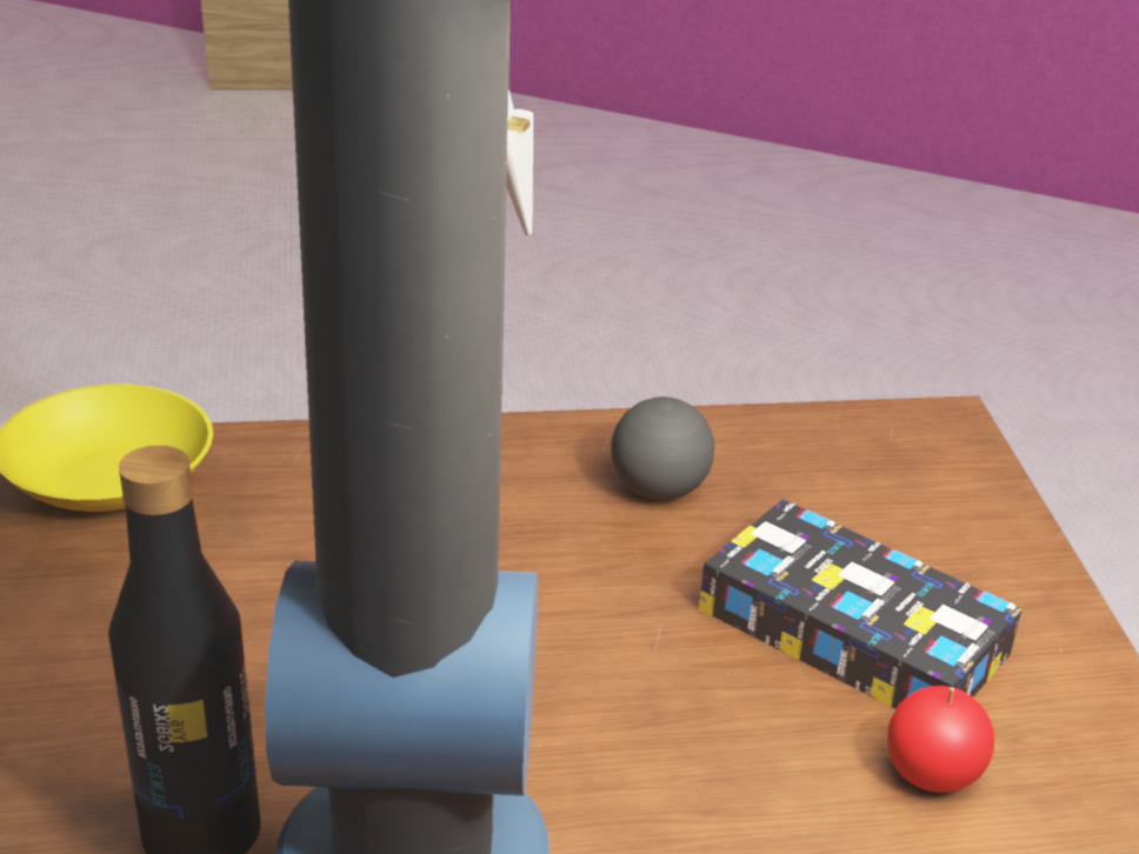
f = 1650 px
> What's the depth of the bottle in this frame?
76.4 cm.
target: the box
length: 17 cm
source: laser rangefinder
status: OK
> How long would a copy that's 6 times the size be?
102 cm.
